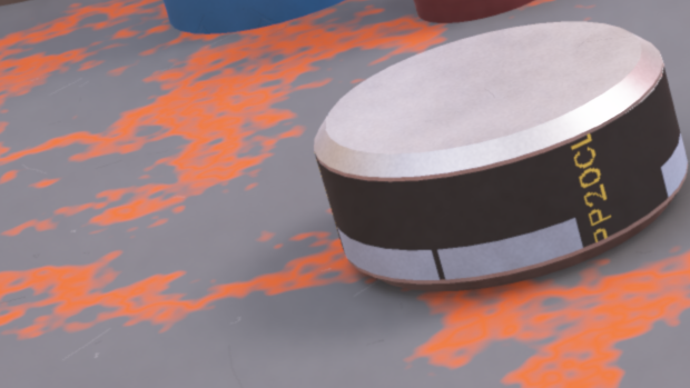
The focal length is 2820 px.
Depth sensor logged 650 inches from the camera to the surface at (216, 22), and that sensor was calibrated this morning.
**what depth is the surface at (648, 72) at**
25.6 inches.

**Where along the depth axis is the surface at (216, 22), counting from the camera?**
About 34.8 inches, going by the photo. Is 650 inches a typo?

